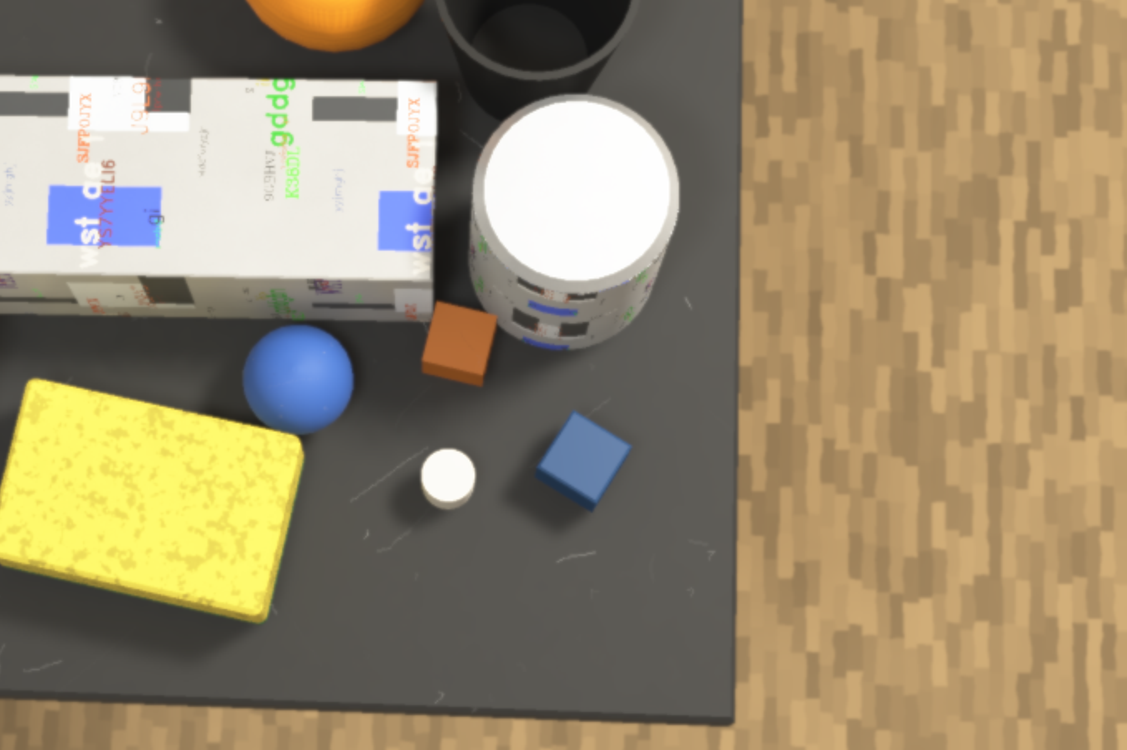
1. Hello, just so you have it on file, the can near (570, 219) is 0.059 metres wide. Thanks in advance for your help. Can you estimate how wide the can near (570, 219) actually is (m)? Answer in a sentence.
Width-wise, the can near (570, 219) comes in at 0.059 meters.
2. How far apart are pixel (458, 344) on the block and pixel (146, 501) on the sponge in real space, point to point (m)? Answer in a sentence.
The Euclidean distance from pixel (458, 344) on the block to pixel (146, 501) on the sponge measures 0.111 meters.
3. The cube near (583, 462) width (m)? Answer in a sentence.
The physical width of the cube near (583, 462) comes out to 0.021 meters.
